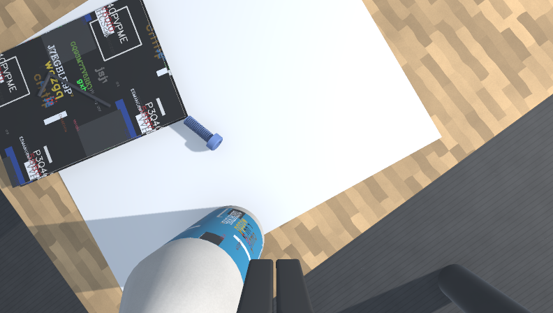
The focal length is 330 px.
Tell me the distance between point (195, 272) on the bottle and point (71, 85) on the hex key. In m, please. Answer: ~0.244 metres.
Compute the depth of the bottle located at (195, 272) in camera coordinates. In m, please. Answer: ~0.158 metres.
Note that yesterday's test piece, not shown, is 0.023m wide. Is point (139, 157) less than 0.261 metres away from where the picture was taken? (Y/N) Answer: N.
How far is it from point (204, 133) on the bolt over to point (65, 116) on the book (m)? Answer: ~0.134 metres.
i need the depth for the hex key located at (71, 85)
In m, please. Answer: ~0.304 metres.
